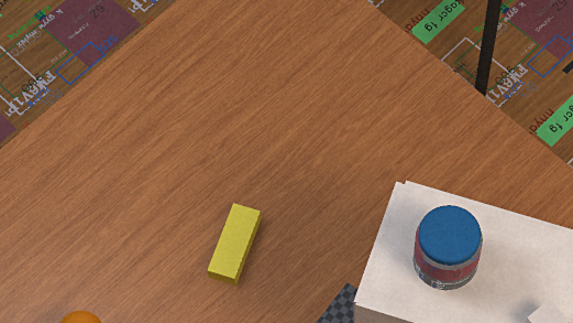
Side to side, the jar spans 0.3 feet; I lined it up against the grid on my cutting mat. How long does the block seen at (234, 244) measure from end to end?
0.5 feet
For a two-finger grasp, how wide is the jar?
0.3 feet
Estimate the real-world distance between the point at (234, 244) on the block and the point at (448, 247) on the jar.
1.9 feet
